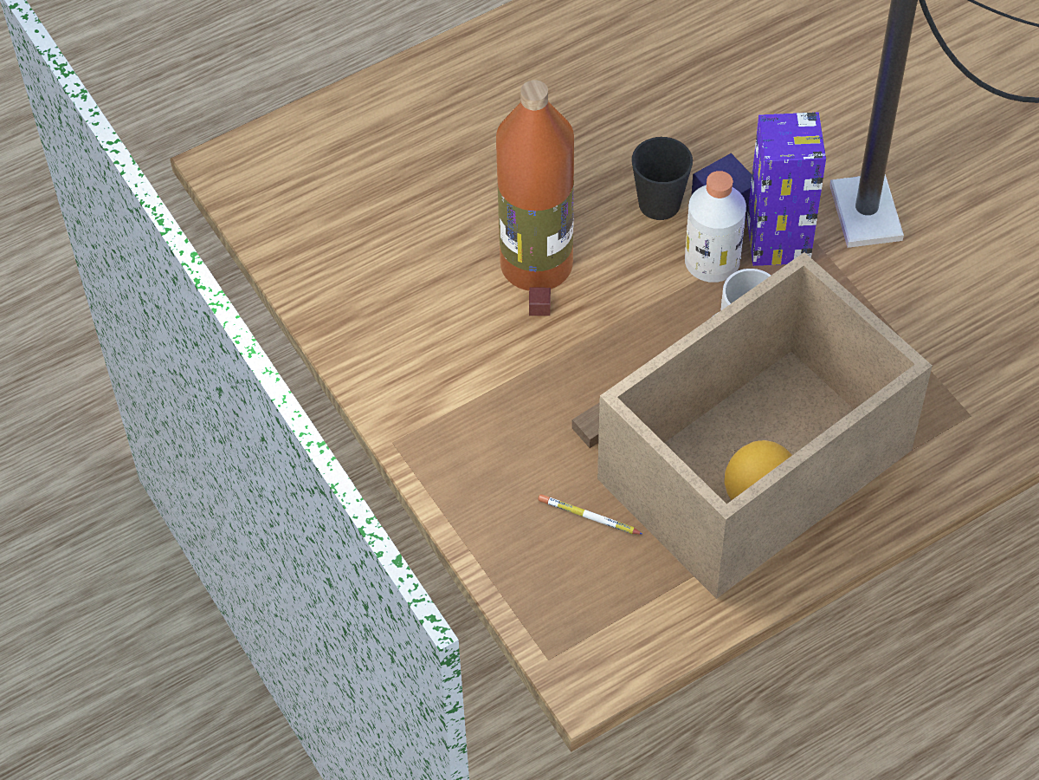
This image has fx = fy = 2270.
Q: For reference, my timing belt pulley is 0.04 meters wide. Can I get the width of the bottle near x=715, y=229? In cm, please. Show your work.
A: Distance from the camera: about 265.1 cm
Endpoints: (687, 223), (743, 229)
Size in pixels = sqrt((743 - 687)^2 + (229 - 223)^2) = 56 px
Real size = distance from the camera * size in pixels / focal length = 265.1 * 56 / 2270 = 6.5 cm
